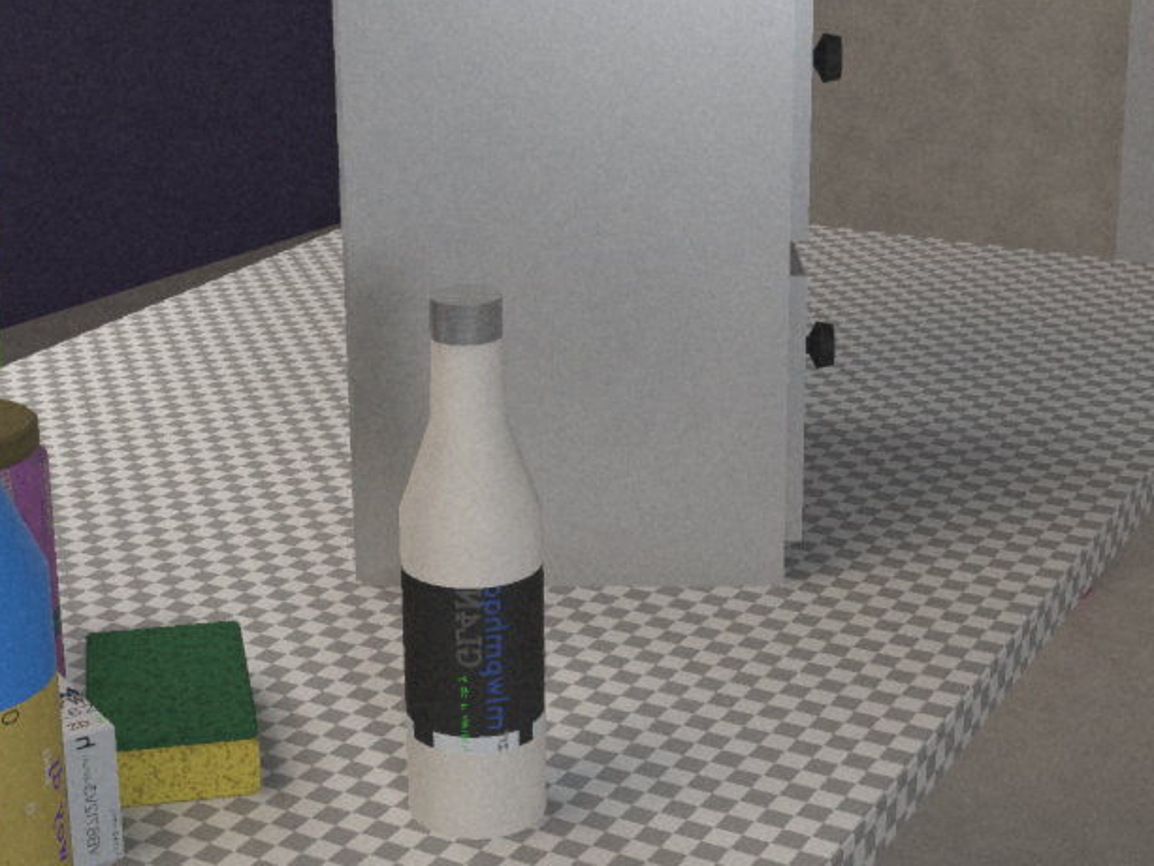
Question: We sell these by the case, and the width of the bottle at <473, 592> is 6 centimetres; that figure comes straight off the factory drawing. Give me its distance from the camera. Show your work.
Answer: Real span = 6.0 cm (your figure)
Edge pixels: (402, 564), (543, 559)
Span in pixels = √((543 − 402)² + (564 − 559)²) = 141 px
Focal length ≈ 2200 px
Depth = focal length × real span ÷ span in pixels = 2200 × 6.0 ÷ 141 = 93.6 cm
